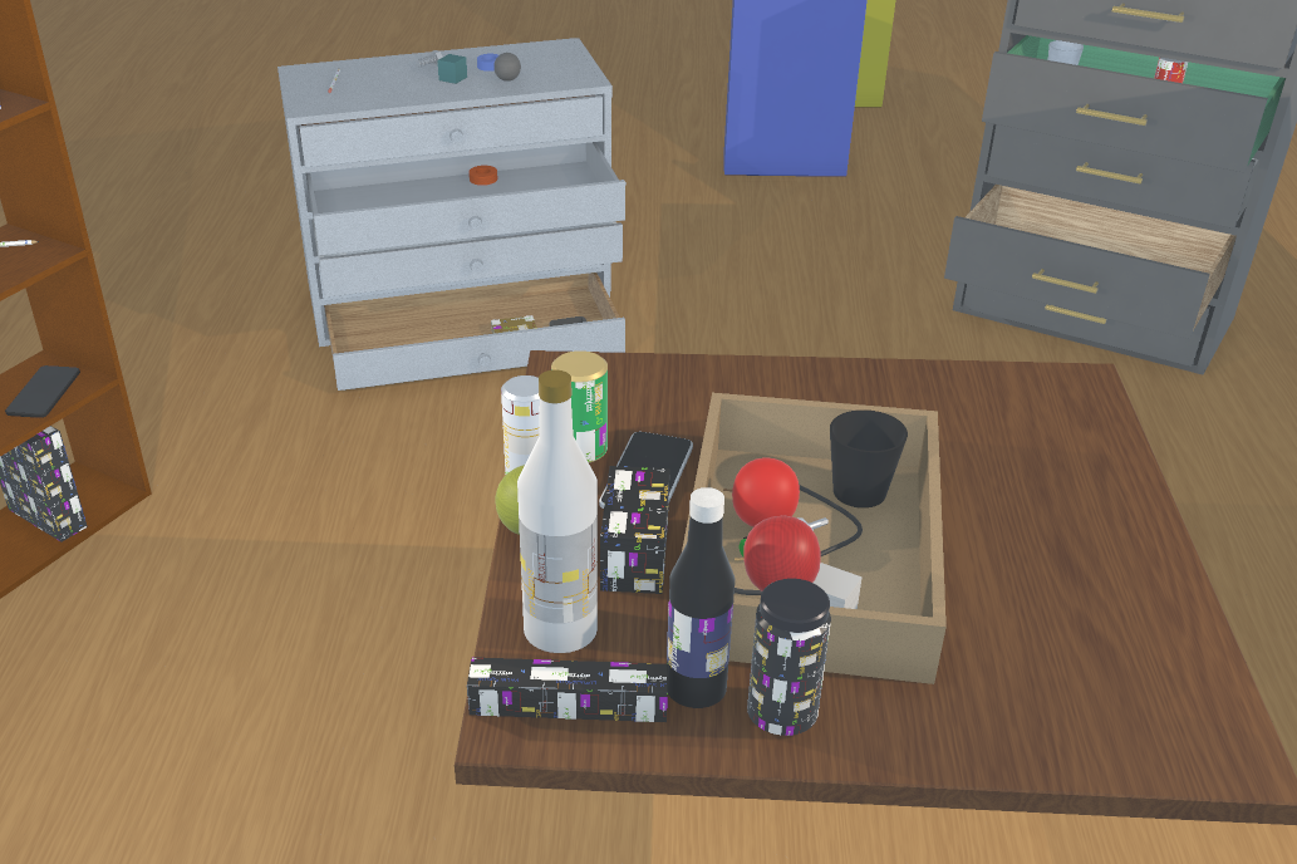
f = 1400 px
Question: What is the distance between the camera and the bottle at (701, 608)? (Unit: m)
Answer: About 1.28 metres

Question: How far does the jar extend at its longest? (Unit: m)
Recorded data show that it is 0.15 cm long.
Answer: I think there's been a mix-up: it looks like 0.15 metres, not 0.15 cm.

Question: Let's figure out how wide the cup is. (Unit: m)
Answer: About 0.07 metres

